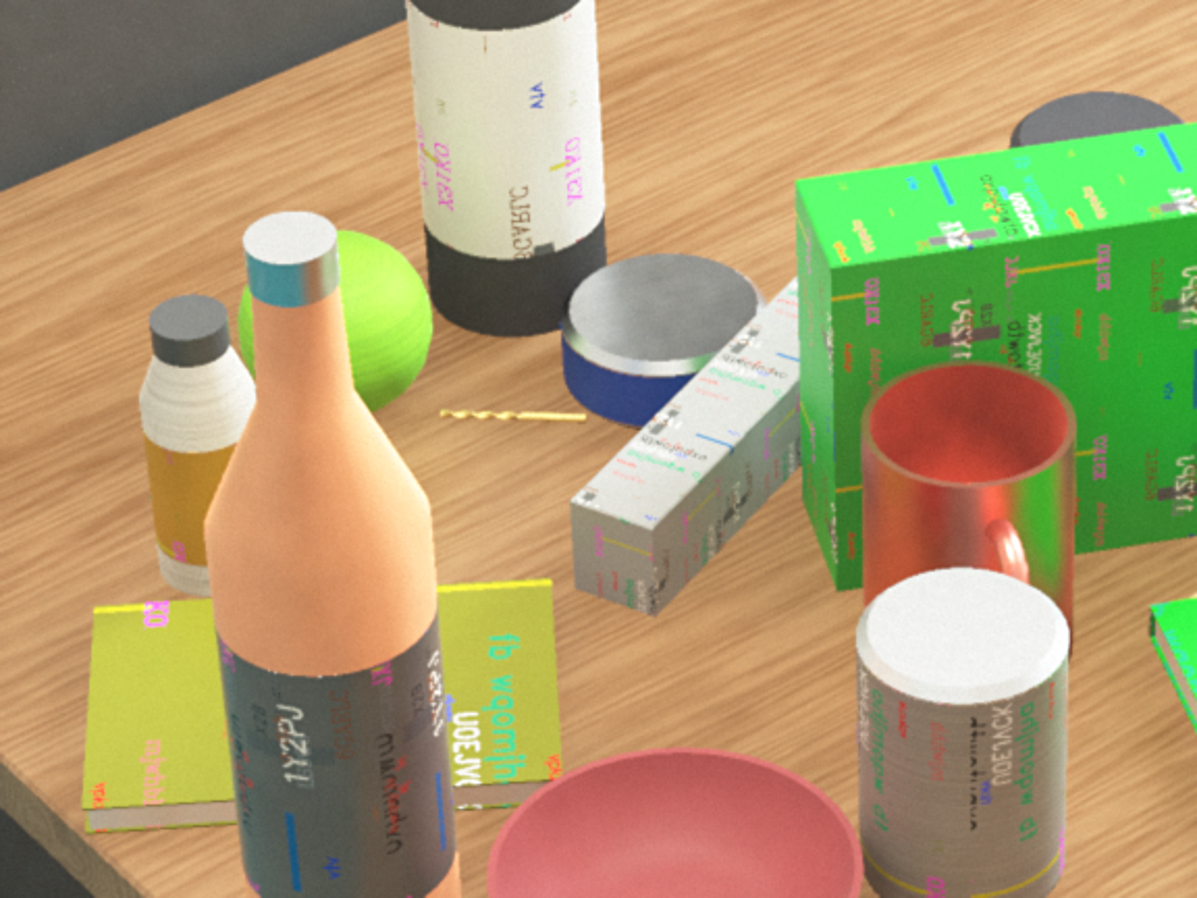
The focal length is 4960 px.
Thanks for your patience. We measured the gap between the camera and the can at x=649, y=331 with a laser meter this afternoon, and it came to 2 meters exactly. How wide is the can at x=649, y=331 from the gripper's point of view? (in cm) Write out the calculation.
Depth ≈ 200.0 cm (from the question)
Edges: (571, 395), (707, 261)
Span in pixels = √((707 − 571)² + (395 − 261)²) = 191 px
Physical span = depth × span in pixels ÷ focal length = 200.0 × 191 ÷ 4960 = 7.7 cm
